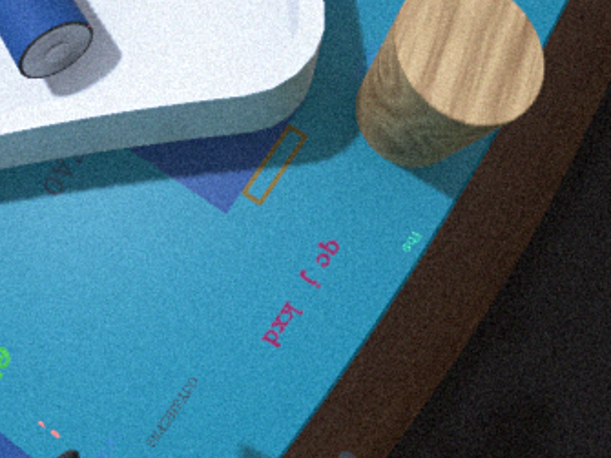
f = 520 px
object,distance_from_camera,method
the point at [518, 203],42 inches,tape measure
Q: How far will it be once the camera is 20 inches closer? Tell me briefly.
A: It works out to 22 inches.
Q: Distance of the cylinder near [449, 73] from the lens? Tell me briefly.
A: Depth: 6.5 inches.
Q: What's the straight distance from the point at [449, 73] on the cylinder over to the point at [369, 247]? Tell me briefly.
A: 4.1 inches
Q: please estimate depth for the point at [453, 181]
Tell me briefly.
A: The depth is 9.9 inches.
